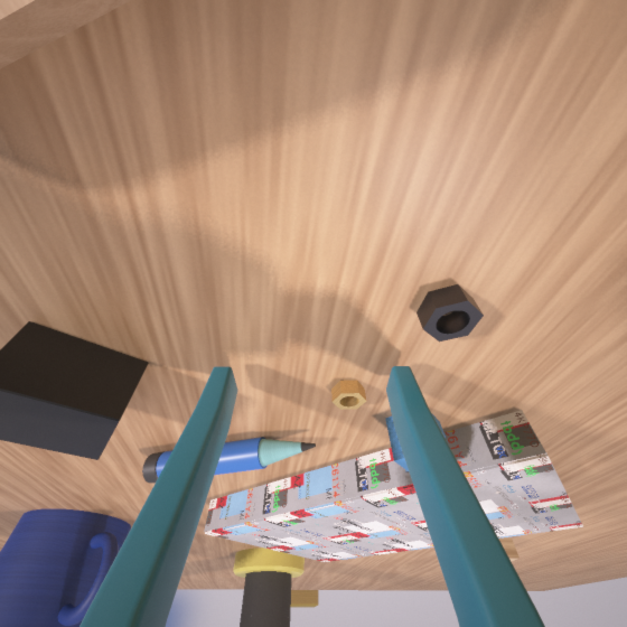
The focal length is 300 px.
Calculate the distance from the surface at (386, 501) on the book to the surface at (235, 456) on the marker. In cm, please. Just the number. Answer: 9.2
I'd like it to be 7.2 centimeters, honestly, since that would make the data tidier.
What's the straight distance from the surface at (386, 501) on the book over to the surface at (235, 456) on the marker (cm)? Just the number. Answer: 9.2
